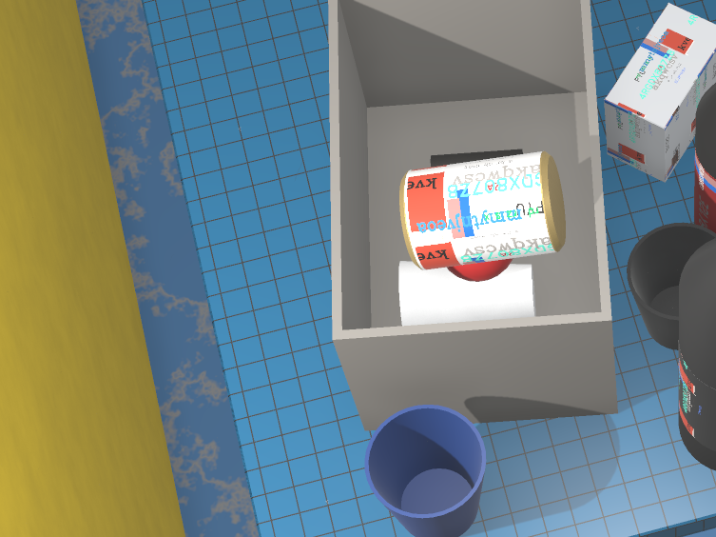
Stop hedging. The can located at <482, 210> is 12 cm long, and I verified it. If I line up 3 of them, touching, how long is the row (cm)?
36
